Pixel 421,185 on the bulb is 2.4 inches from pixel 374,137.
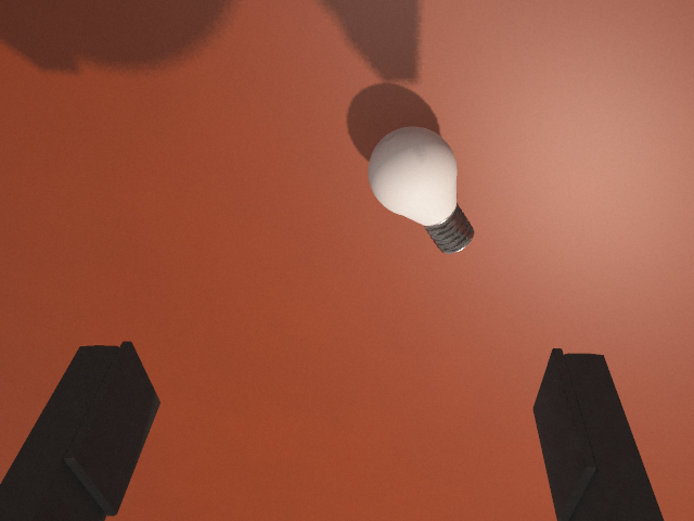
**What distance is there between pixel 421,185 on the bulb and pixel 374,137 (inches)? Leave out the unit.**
2.4

